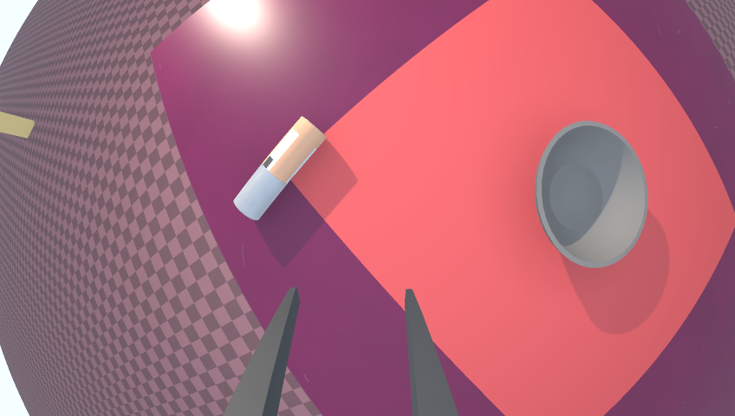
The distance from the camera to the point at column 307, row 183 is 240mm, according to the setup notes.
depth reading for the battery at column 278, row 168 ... 218mm.
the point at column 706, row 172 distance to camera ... 184mm.
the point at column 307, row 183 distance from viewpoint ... 240mm.
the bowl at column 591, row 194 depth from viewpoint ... 203mm.
